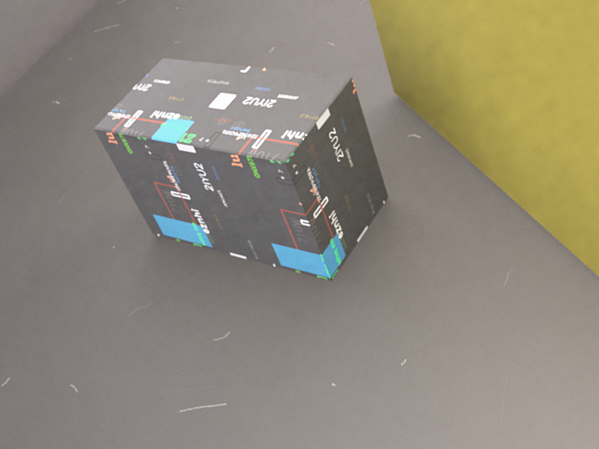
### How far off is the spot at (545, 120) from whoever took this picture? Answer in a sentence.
It's 0.355 m away.

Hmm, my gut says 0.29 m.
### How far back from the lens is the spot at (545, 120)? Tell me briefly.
0.355 m, roughly.

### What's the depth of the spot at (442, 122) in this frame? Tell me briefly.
Close to 0.47 m.

